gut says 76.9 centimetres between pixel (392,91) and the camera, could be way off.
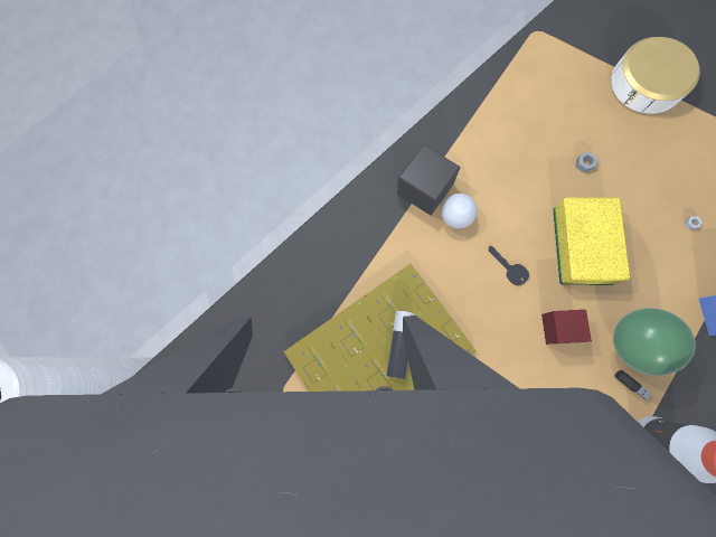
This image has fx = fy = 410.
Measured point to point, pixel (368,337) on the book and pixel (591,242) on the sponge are 26 centimetres apart.
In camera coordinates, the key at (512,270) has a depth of 46.4 centimetres.
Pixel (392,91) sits 147.1 centimetres from the camera.
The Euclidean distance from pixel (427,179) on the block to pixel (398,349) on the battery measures 18.6 centimetres.
